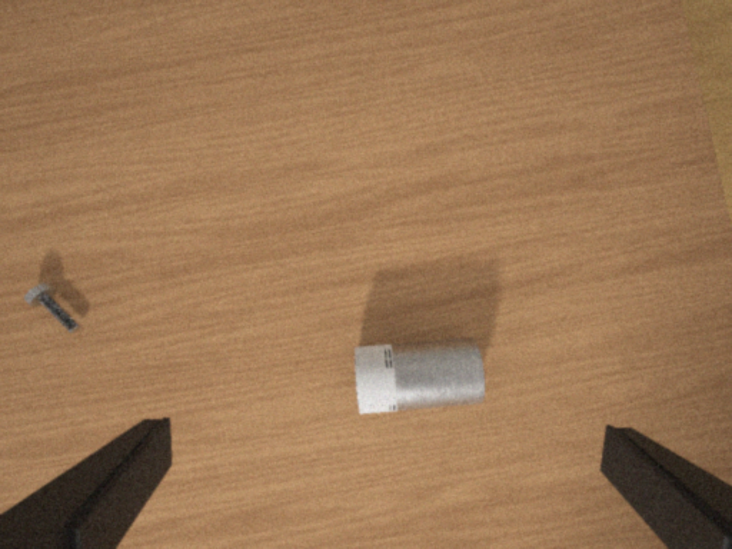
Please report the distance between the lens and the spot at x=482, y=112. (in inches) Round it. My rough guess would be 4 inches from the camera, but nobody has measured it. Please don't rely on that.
Estimated at 10 inches.
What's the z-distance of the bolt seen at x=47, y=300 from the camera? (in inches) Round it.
The depth is 9 inches.
